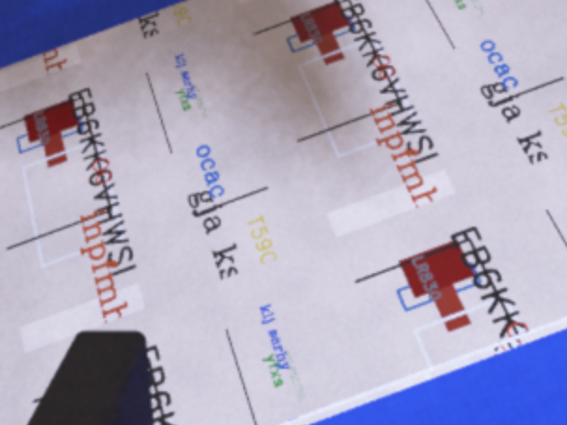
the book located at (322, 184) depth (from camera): 20.2 cm.
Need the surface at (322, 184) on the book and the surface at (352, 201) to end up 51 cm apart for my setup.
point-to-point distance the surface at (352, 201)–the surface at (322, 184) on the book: 1 cm.
